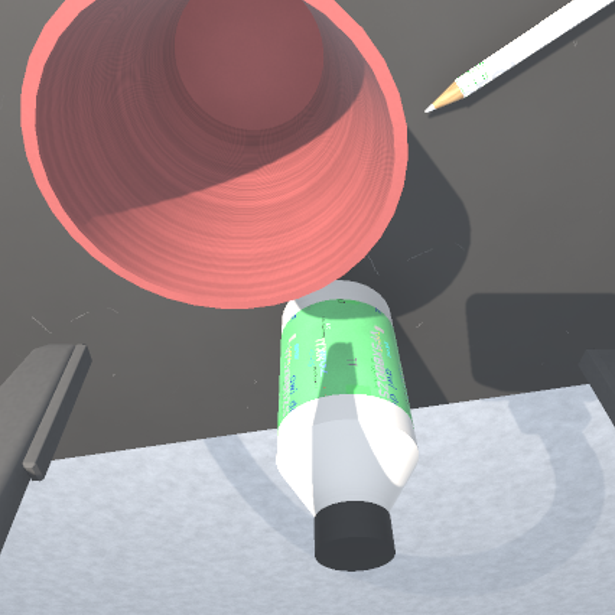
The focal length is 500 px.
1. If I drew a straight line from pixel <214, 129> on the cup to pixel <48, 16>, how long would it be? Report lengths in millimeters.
I get 70 mm.
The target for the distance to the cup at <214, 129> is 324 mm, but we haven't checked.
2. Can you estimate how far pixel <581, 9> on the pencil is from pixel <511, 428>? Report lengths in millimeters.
The distance is about 1970 mm.
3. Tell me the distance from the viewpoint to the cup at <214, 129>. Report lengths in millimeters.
About 195 mm from the camera.
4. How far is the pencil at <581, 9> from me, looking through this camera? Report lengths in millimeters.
I'd estimate 170 mm.
